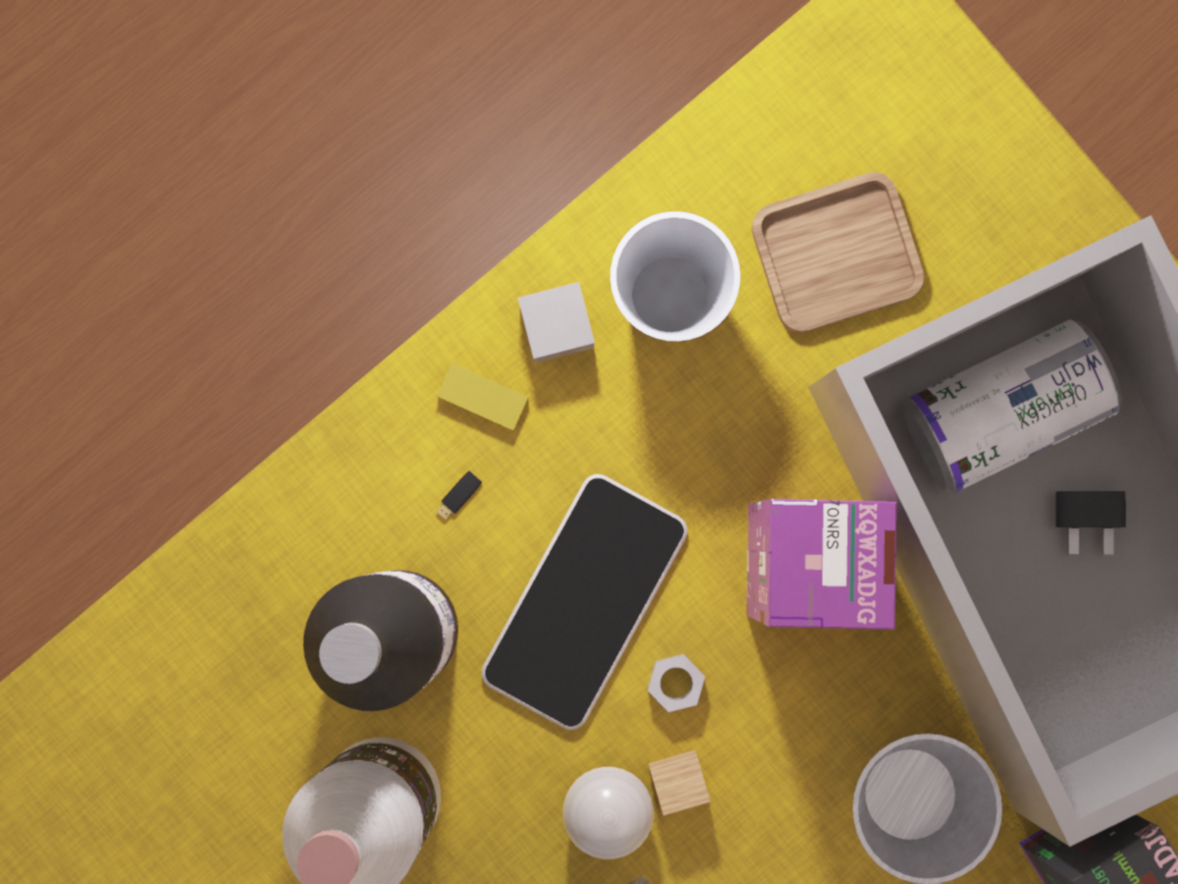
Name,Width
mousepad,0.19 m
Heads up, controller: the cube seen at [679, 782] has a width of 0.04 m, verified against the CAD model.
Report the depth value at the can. Approx. 1.87 m
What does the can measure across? Approx. 0.09 m
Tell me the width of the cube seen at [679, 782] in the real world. 0.04 m
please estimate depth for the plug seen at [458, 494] Approx. 1.95 m
